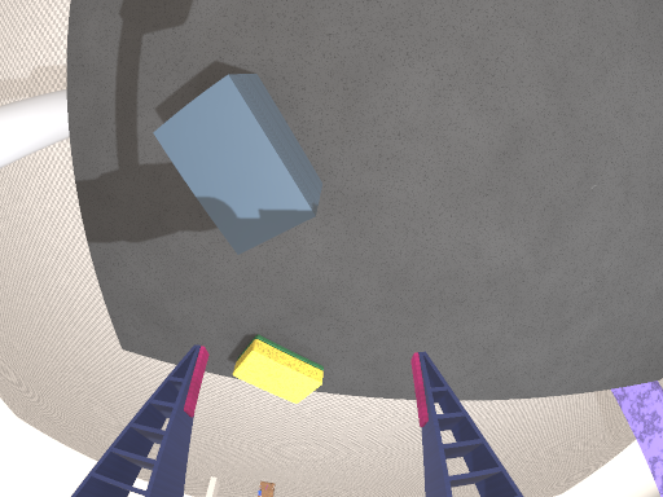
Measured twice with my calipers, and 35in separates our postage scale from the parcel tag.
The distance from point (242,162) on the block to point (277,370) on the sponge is 9.3in.
